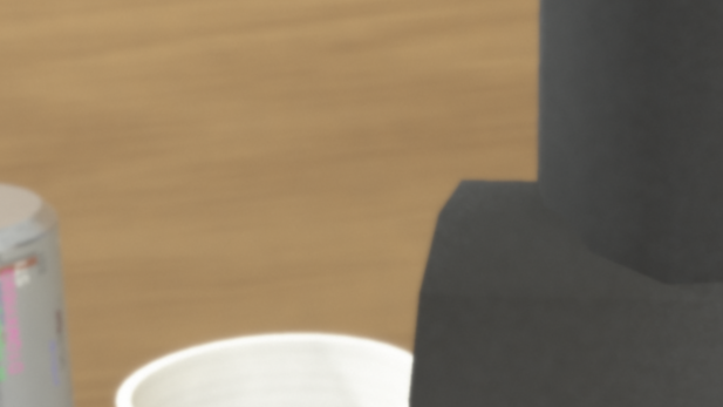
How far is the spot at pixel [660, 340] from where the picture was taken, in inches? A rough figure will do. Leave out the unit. 29
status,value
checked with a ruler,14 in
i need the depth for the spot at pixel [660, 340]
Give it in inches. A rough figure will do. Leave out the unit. 14
